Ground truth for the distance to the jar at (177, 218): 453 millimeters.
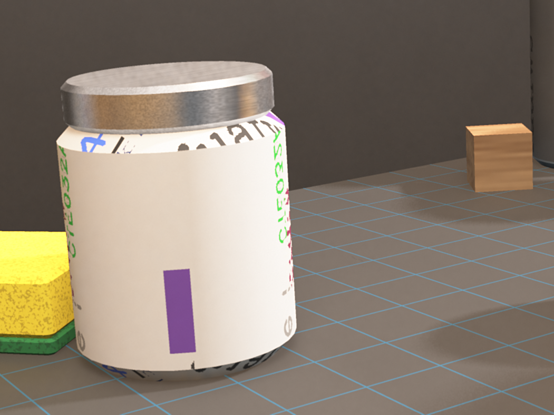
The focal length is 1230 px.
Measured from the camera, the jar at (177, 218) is 453 millimeters away.
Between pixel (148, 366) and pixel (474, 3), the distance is 933 millimeters.
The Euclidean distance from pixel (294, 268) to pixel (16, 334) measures 160 millimeters.
